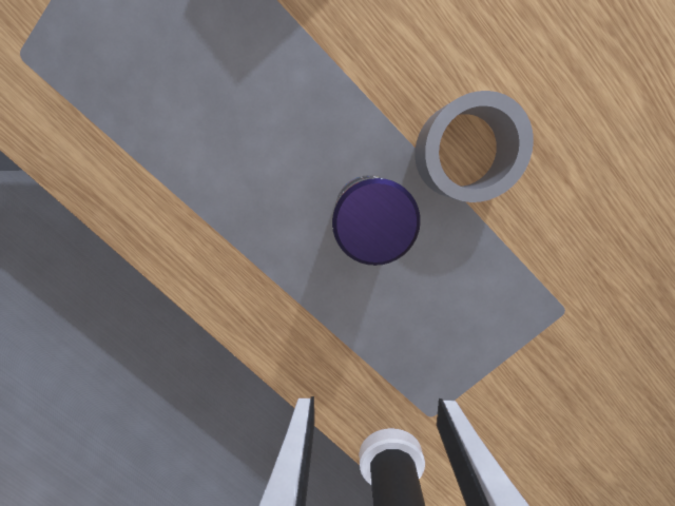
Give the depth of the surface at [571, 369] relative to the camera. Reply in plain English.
The depth is 0.422 m.
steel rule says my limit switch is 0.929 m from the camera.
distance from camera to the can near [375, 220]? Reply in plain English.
Close to 0.266 m.
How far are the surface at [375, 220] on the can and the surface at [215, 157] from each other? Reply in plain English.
About 0.21 m, straight-line.
